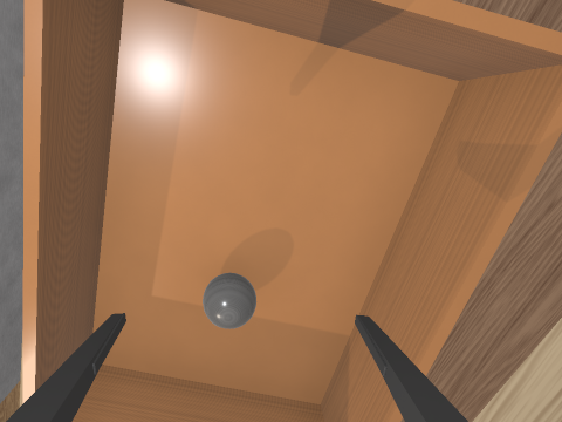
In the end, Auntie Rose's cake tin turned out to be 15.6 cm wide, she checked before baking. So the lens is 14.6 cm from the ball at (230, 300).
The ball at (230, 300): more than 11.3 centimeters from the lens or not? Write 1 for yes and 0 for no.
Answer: 1
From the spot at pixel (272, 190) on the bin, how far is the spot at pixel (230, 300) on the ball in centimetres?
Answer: 6.2
